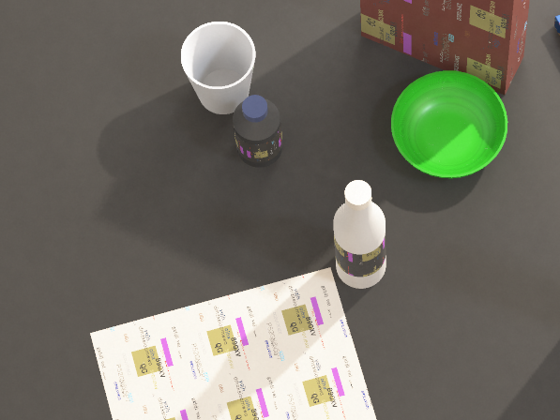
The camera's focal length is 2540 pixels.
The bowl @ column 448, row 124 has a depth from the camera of 3.1 m.
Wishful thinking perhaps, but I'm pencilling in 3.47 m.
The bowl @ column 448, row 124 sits 3.1 m from the camera.
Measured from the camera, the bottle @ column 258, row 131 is 3.01 m away.
